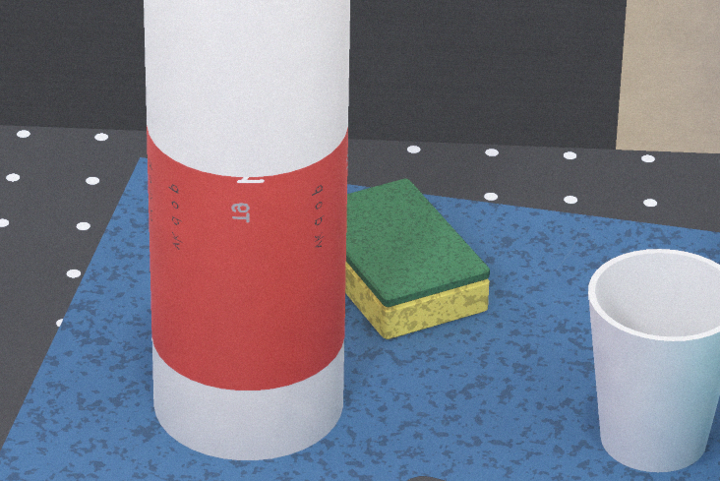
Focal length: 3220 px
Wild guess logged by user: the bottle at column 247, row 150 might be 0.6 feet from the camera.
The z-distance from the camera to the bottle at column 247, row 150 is 4.5 feet.
